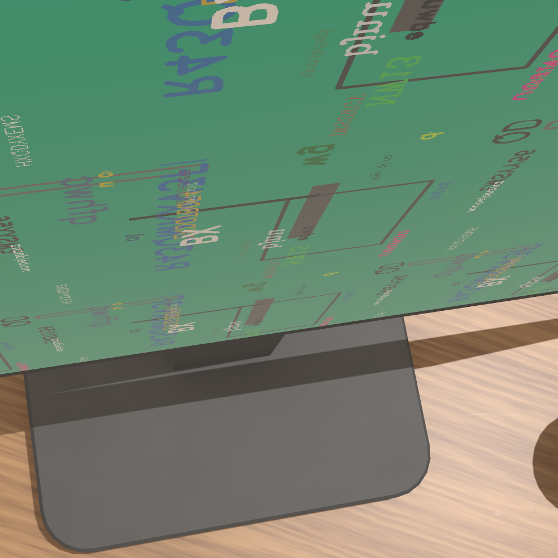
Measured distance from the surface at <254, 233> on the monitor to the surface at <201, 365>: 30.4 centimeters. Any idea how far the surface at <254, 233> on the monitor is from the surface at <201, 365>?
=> 30.4 centimeters
